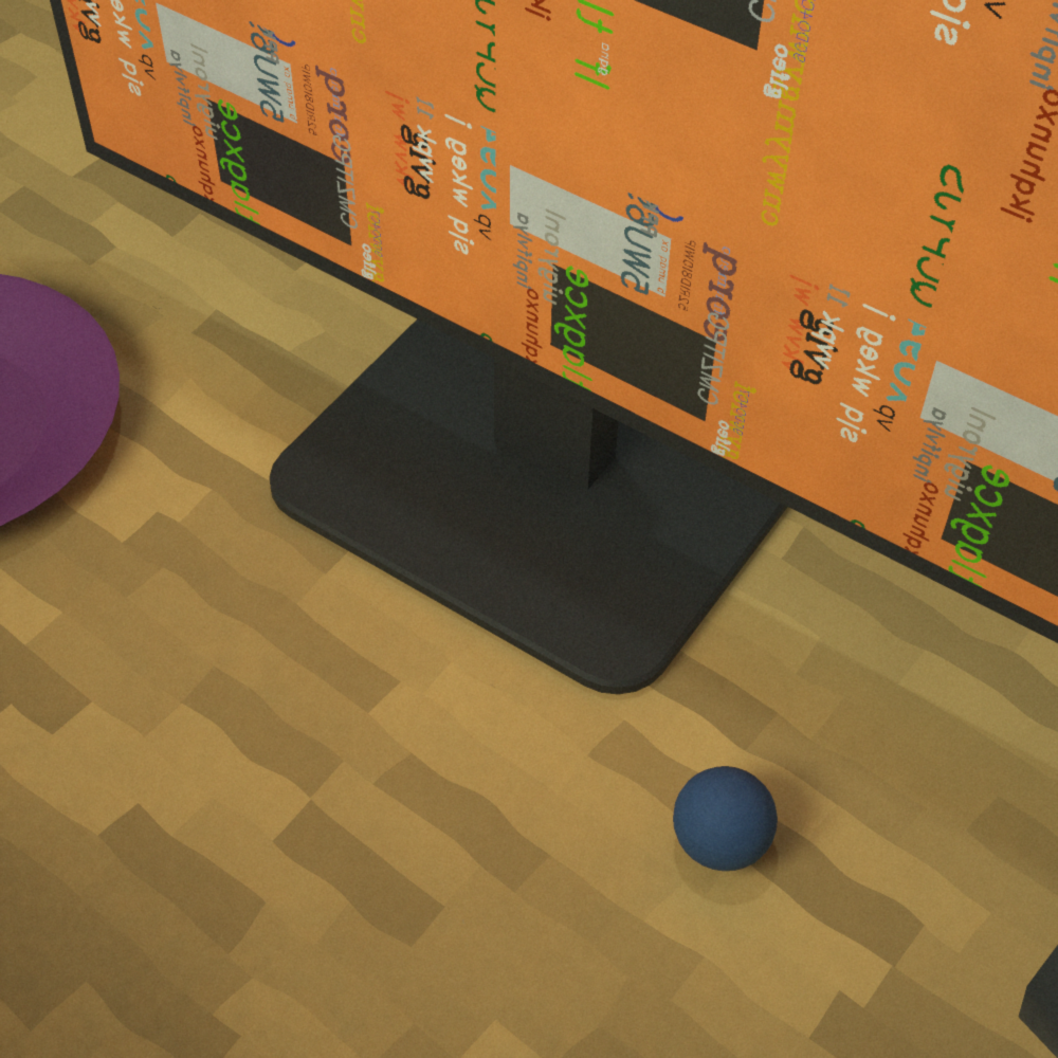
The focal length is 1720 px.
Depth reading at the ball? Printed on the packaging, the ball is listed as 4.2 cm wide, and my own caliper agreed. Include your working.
Real size = 4.2 cm (given)
Edge pixels: (687, 781), (762, 855)
Size in pixels = √((762 − 687)² + (855 − 781)²) = 105 px
Distance from the camera = focal length × real size / size in pixels = 1720 × 4.2 / 105 = 68.8 cm
